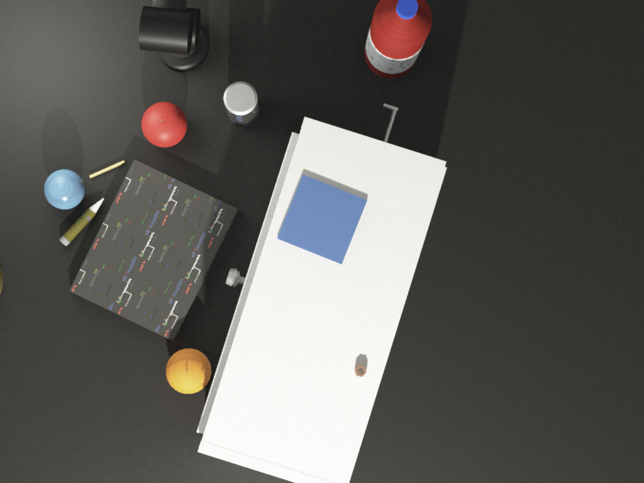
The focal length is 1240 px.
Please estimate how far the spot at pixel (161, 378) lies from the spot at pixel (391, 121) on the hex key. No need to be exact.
0.6 meters
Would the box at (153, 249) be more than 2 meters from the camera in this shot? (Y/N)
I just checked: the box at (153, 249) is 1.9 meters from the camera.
N
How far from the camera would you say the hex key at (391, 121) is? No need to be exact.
1.9 meters
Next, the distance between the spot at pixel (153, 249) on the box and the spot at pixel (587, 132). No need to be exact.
0.7 meters
